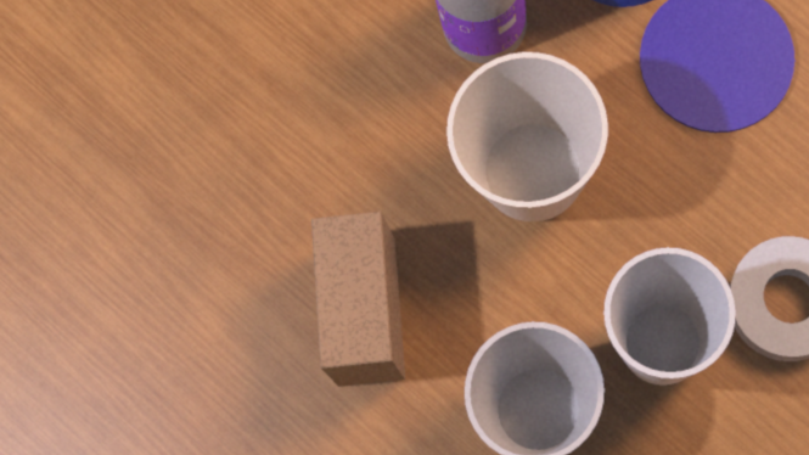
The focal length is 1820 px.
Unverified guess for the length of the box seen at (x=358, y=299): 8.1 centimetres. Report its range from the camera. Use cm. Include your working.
Physical size ~ 9.6 cm
Edge pixels: (350, 214), (363, 383)
Size in pixels = sqrt((363 - 350)**2 + (383 - 214)**2) = 169 px
Depth = focal length * physical size / size in pixels = 1820 * 9.6 / 169 = 103.4 cm
